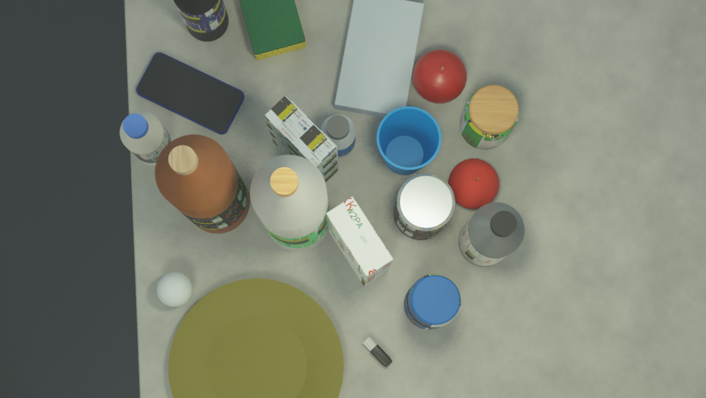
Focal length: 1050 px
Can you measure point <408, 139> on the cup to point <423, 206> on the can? 152 millimeters.
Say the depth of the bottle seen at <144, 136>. 1335 millimeters.
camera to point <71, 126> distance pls 2310 millimeters.
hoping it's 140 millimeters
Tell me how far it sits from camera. 2310 millimeters.
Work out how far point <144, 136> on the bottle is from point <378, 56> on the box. 339 millimeters.
